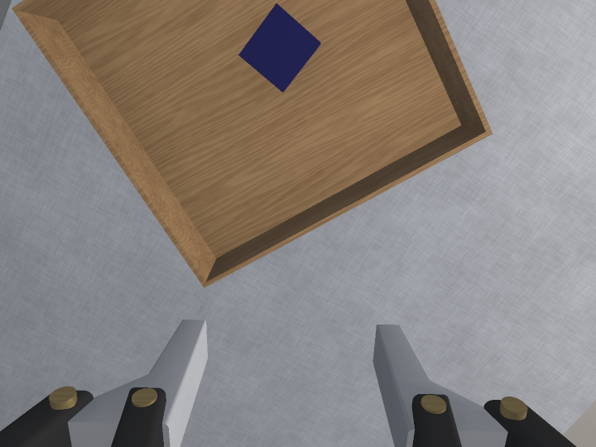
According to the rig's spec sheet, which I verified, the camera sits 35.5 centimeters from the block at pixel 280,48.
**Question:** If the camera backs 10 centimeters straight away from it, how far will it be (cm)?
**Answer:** 45.5

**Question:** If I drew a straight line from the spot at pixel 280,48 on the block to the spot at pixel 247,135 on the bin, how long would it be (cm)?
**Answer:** 9.4

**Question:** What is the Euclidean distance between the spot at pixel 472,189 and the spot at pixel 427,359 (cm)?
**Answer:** 19.4

